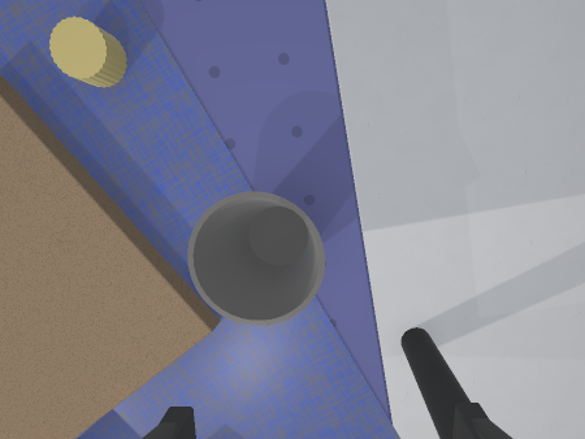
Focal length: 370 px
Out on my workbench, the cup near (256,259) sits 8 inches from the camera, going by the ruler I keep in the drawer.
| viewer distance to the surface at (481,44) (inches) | 28 |
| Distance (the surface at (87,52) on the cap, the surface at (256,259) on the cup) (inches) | 5 |
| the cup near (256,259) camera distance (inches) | 8 |
